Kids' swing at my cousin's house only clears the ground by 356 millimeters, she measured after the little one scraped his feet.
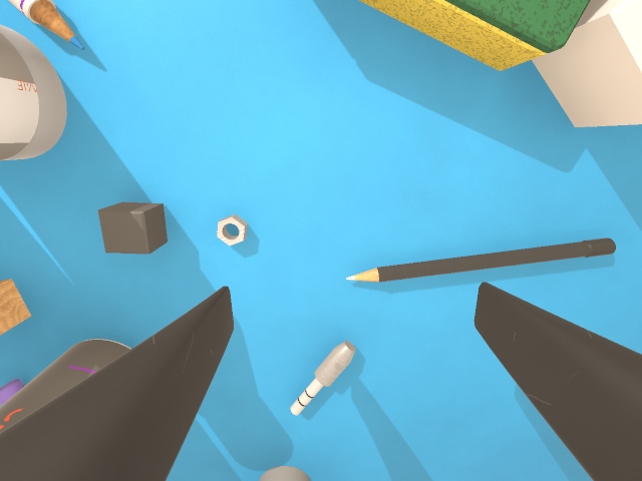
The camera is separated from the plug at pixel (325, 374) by 174 millimeters.
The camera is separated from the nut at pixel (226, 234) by 156 millimeters.
